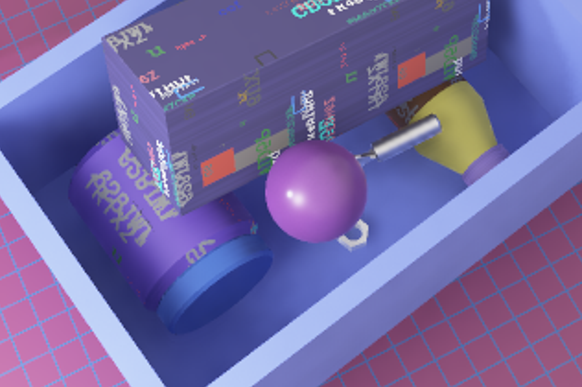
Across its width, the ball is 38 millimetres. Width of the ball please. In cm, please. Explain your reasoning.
True size ≈ 3.8 cm (from the question)
There's nothing to calculate: the width is 3.8 cm.
